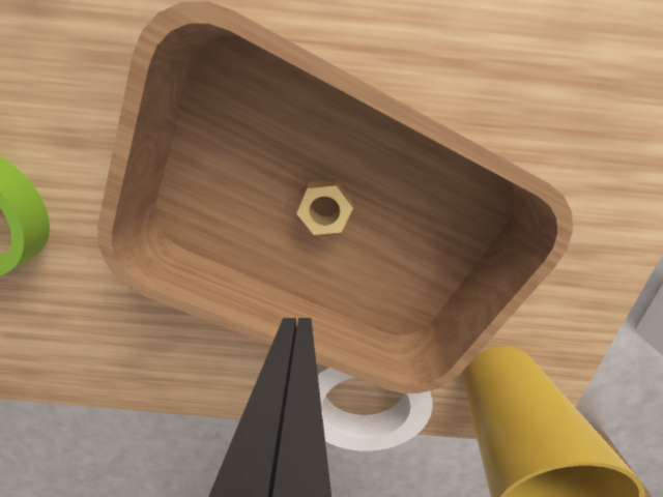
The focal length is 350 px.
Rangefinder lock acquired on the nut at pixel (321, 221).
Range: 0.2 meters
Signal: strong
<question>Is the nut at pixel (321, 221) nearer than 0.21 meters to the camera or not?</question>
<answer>Yes.</answer>
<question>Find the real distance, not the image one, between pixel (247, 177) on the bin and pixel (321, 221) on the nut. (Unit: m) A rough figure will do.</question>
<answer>0.05 meters.</answer>
